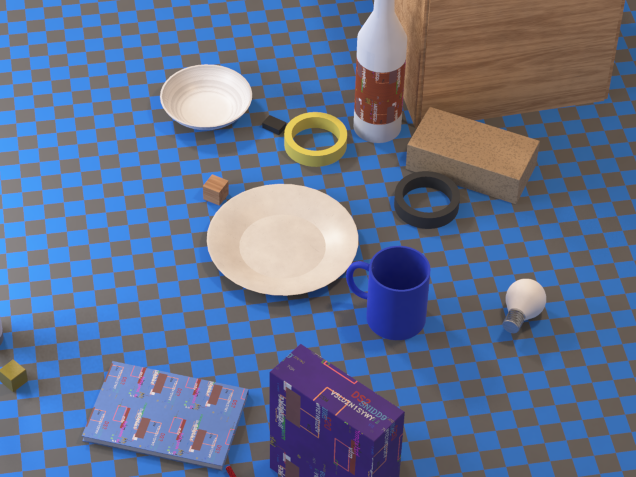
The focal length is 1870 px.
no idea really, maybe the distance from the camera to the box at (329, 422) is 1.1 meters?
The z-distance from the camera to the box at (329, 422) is 2.3 meters.
